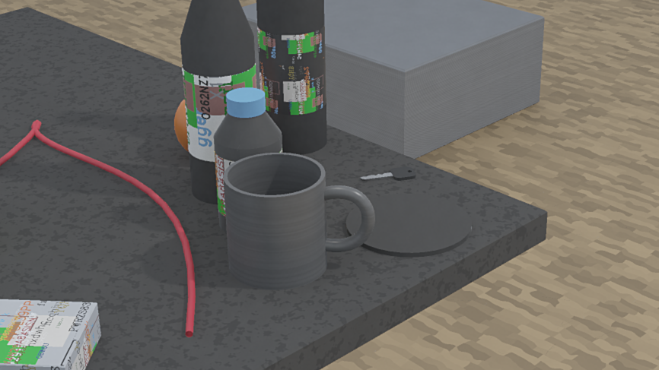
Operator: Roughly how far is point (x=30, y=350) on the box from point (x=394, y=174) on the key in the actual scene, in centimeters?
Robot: 39.2
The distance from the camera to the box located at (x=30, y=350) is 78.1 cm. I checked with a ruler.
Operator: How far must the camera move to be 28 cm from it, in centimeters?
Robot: 50.1
